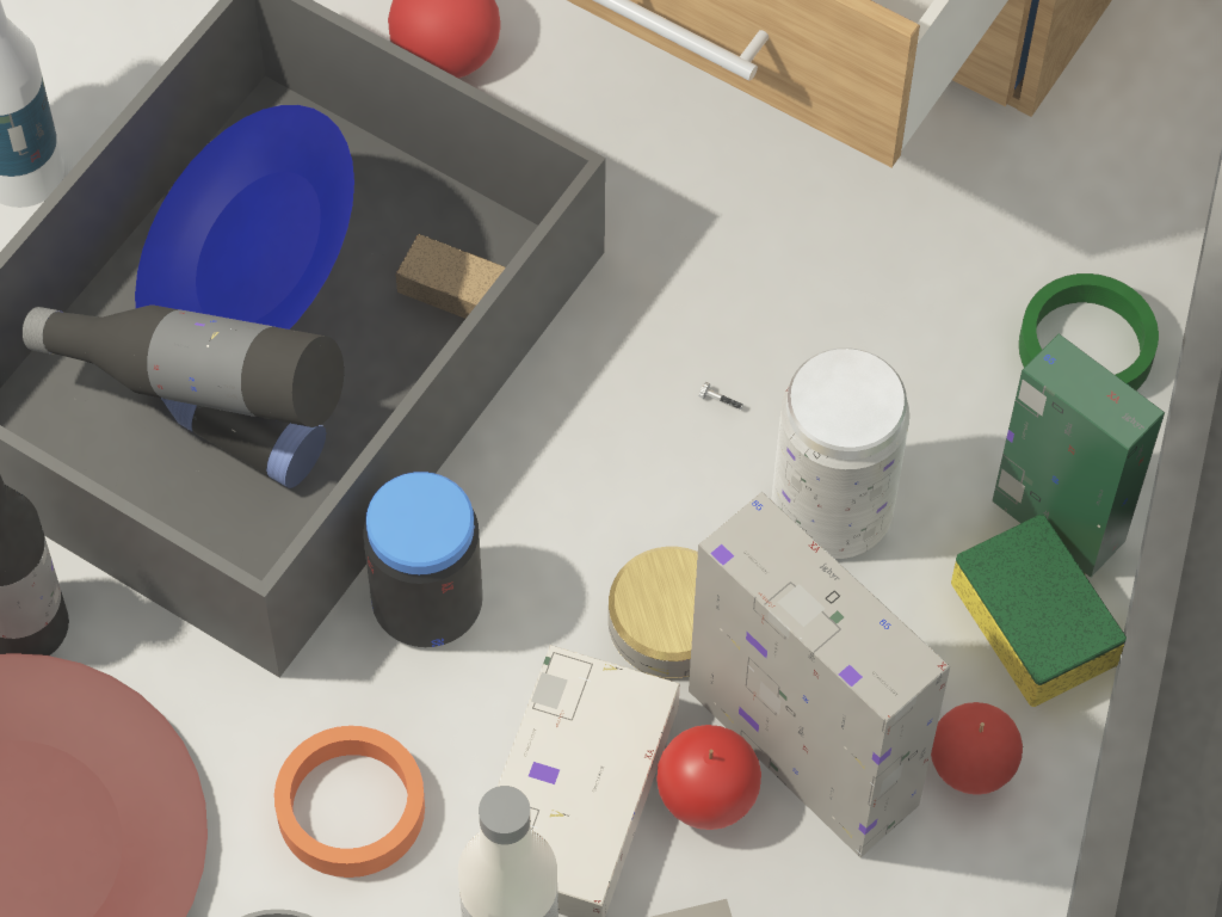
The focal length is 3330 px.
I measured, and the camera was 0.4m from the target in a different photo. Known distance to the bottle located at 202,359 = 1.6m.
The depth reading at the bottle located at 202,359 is 1.6m.
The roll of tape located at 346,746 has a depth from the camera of 1.6m.
